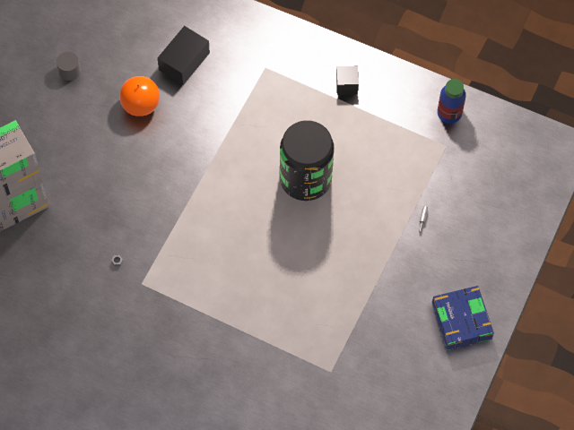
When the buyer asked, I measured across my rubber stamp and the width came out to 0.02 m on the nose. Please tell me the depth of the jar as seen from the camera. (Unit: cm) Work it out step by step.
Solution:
True size ≈ 8.4 cm
Endpoints: (280, 160), (333, 160)
Size in the image = 333 - 280 = 53 px
Focal length ≈ 1780 px
Distance from the camera = focal length * true size / size in the image = 1780 * 8.4 / 53 = 282.1 cm
